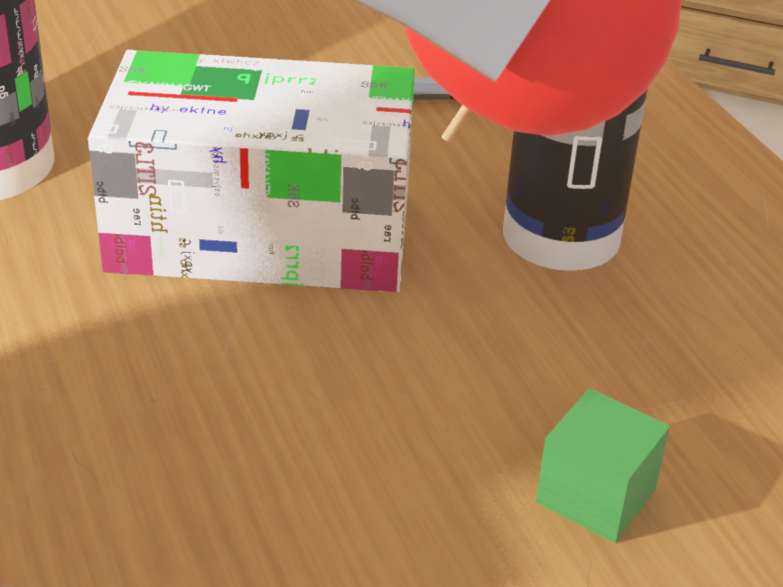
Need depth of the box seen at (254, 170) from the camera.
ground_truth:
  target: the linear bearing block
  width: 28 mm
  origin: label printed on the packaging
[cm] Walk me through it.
Real size ~ 12.3 cm
Opposite edges: (91, 160), (407, 180)
Size in the image = sqrt((407 - 91)**2 + (180 - 160)**2) = 317 px
Focal length ~ 1360 px
Distance = focal length * real size / size in the image = 1360 * 12.3 / 317 = 52.8 cm
